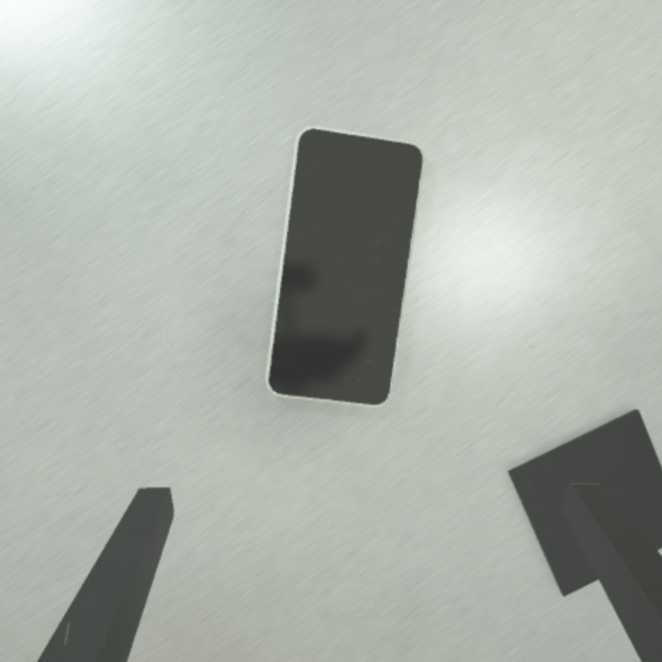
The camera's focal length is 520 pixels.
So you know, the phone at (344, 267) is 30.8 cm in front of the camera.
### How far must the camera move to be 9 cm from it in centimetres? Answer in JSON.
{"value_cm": 21.8}

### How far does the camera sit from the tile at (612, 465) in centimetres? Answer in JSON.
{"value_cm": 34.1}

